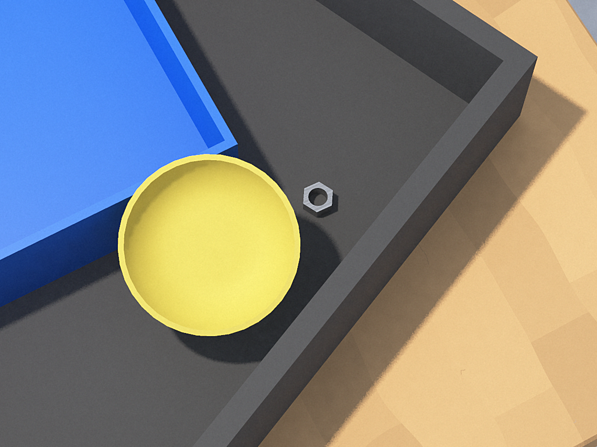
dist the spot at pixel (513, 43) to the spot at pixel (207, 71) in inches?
~7.2 inches.
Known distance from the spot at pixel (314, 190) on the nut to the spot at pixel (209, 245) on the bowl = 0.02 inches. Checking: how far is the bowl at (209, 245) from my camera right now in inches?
~36.3 inches.
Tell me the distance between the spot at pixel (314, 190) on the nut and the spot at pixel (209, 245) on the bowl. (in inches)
I think there's been a mix-up: it looks like 3.2 inches, not 0.02 inches.
